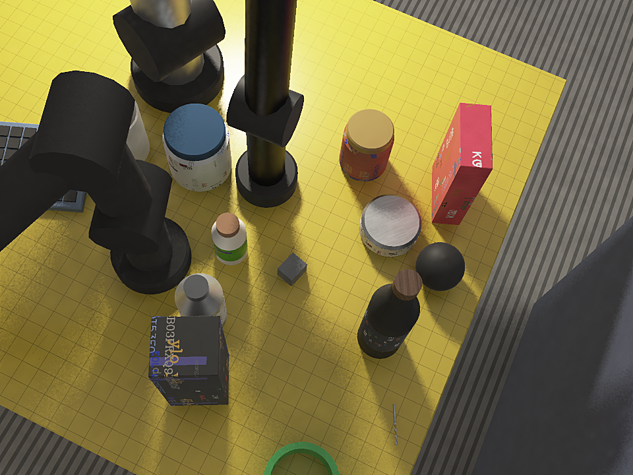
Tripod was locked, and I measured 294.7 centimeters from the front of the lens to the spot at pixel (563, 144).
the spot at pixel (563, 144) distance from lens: 294.7 centimeters
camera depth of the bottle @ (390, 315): 113.9 centimeters
